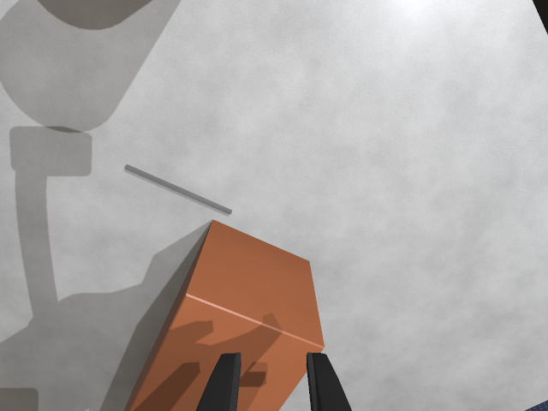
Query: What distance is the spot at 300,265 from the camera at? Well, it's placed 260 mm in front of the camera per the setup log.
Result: 260 mm
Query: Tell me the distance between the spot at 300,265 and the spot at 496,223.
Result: 148 mm
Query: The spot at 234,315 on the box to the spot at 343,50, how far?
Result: 167 mm
